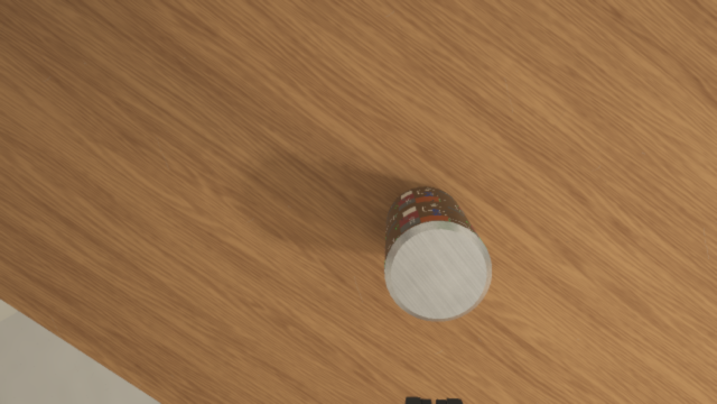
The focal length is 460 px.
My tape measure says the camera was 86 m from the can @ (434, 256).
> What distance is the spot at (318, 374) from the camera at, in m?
0.439 m.
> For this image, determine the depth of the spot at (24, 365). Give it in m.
1.544 m.
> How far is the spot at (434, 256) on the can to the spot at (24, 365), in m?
1.794 m.
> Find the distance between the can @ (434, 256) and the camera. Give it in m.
About 0.279 m, going by the photo. Is 86 m a typo?
